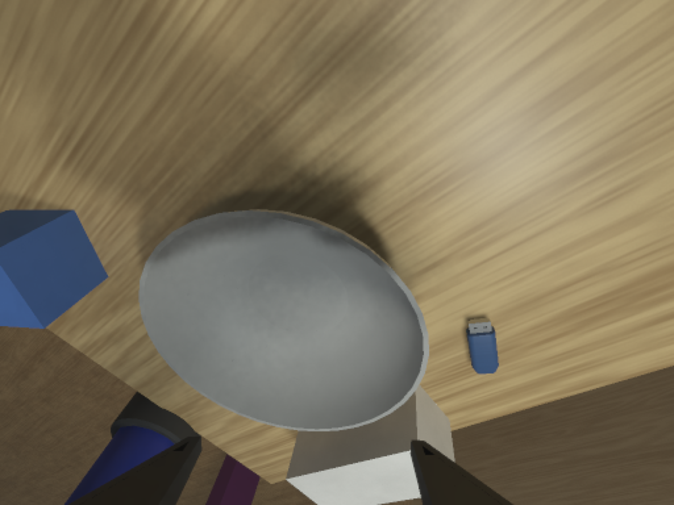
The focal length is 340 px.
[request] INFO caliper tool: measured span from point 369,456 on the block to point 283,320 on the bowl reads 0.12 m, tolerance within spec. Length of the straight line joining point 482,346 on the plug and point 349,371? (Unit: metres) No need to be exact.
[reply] 0.1 m
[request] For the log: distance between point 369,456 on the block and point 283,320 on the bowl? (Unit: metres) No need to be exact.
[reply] 0.12 m
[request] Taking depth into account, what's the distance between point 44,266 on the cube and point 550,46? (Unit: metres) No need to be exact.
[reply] 0.32 m
